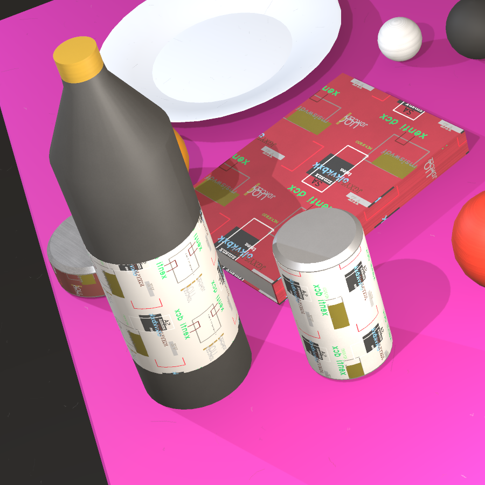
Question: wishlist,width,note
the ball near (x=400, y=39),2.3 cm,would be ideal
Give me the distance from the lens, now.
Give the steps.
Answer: True span ≈ 3.9 cm
Endpoints: (378, 39), (421, 39)
Span in the image = 421 - 378 = 43 px
Focal length ≈ 1670 px
Distance from the camera = focal length * true span / span in the image = 1670 * 3.9 / 43 = 151.5 cm
